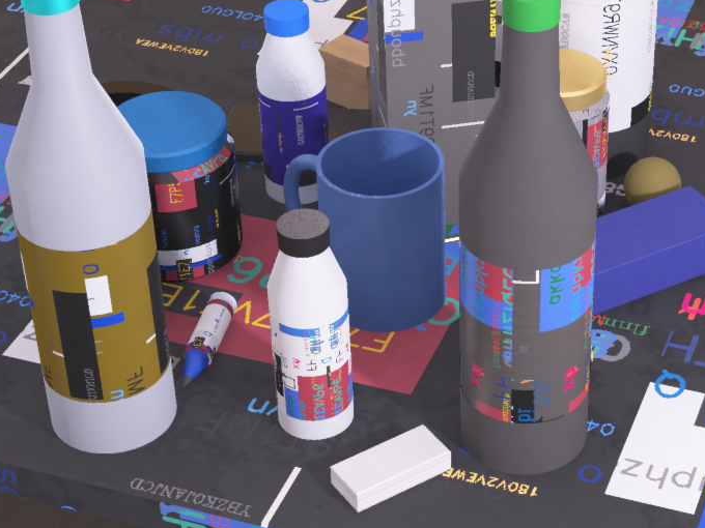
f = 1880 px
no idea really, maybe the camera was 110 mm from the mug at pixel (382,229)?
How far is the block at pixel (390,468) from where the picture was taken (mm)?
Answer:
1086 mm
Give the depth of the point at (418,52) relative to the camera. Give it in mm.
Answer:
1216 mm
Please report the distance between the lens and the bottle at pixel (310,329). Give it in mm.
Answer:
1080 mm
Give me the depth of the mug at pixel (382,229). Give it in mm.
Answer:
1162 mm
